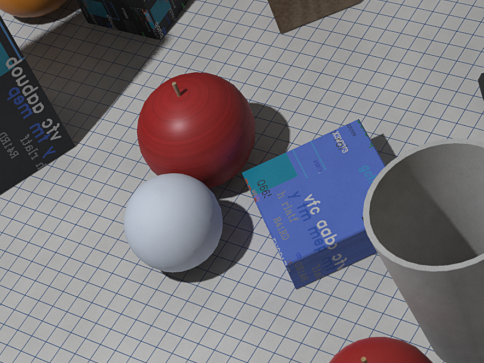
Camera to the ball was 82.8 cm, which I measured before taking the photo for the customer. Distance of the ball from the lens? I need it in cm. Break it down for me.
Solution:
Depth = 82.8 cm (given)
So the depth is 82.8 cm.
